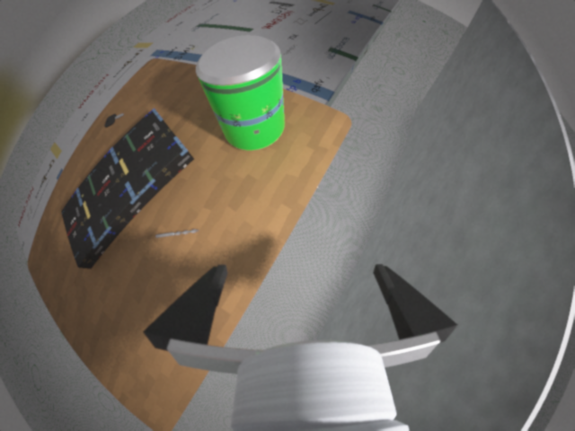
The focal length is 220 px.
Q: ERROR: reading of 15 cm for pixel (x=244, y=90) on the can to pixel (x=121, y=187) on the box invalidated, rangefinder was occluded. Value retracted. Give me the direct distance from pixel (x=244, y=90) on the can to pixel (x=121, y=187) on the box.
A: Just about 18.5 cm.
